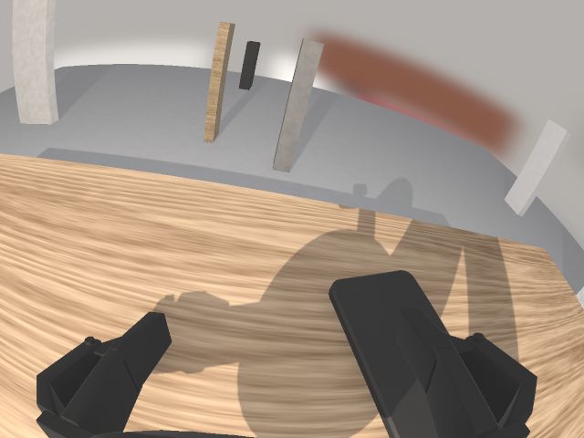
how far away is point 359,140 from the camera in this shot The distance between the lens and point 359,140 is 235.7 cm.
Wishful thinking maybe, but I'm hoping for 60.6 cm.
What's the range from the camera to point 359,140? The z-distance from the camera to point 359,140 is 235.7 cm.
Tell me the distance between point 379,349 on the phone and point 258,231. In the real scene, point 379,349 on the phone and point 258,231 are separated by 11.7 cm, point to point.
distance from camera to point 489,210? The distance between the lens and point 489,210 is 200.1 cm.
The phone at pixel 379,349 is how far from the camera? The range from the camera to the phone at pixel 379,349 is 13.3 cm.
